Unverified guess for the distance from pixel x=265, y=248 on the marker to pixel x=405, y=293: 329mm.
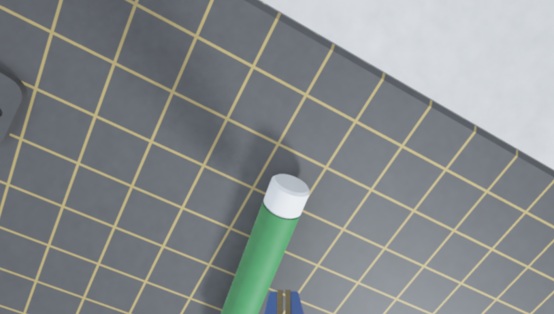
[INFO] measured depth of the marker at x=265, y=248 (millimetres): 139
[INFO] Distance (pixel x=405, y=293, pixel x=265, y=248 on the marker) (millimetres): 74
